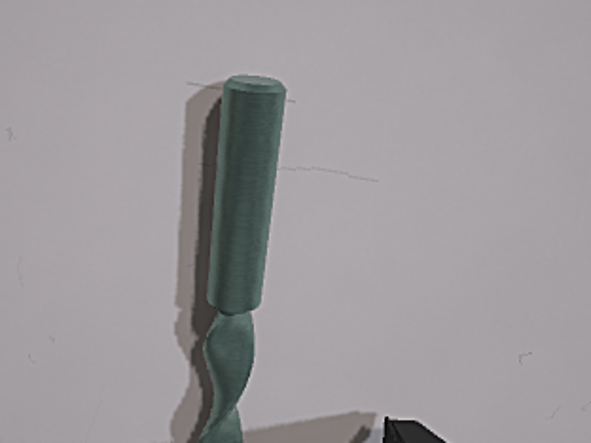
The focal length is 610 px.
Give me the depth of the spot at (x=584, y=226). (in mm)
91 millimeters
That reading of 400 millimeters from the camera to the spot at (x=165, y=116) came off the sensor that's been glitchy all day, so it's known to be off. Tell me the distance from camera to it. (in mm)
80 millimeters
